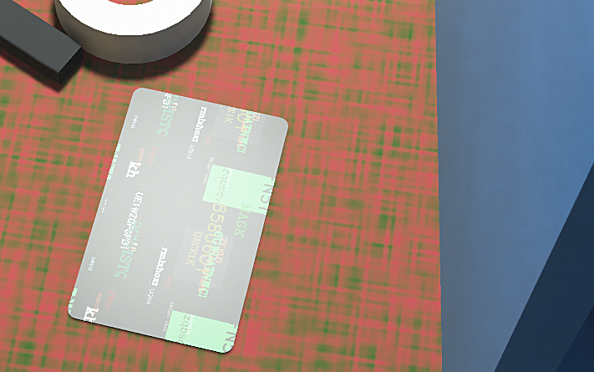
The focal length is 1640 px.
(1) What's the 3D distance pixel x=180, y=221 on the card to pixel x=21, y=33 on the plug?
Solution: 3.4 inches
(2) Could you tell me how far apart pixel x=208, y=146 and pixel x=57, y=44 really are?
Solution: 2.5 inches
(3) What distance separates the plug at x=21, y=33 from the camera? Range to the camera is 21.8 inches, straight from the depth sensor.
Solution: 21.8 inches
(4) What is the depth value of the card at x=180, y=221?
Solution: 21.1 inches
